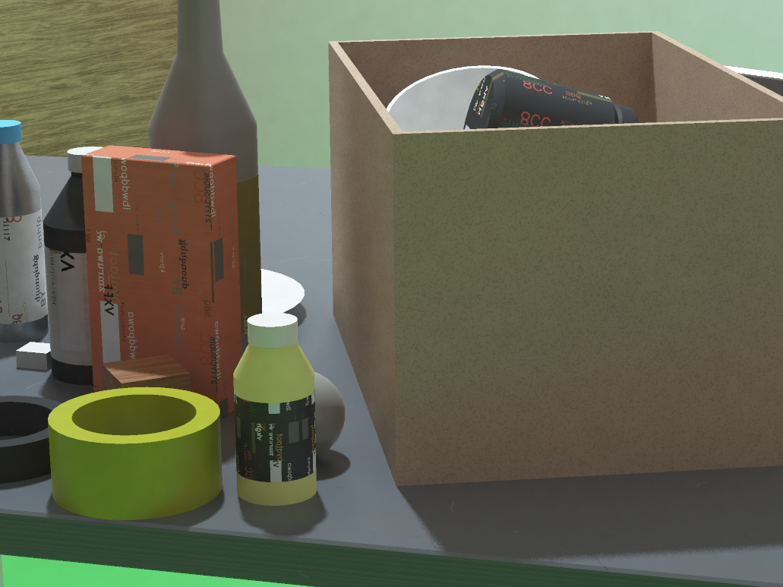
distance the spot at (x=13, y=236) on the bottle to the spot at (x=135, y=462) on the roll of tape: 15 inches
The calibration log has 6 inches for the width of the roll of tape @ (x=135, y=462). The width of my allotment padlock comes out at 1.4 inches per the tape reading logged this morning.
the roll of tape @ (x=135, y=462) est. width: 6 inches
